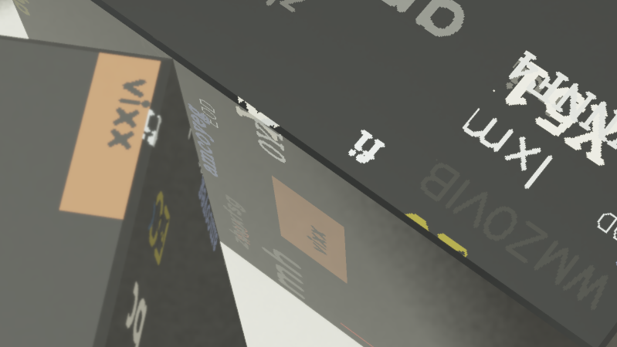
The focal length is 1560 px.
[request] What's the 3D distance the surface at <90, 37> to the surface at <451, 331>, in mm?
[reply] 78 mm.
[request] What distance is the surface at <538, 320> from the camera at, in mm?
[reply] 225 mm.
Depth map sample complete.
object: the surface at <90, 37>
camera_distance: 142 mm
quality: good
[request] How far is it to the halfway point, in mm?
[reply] 71 mm.
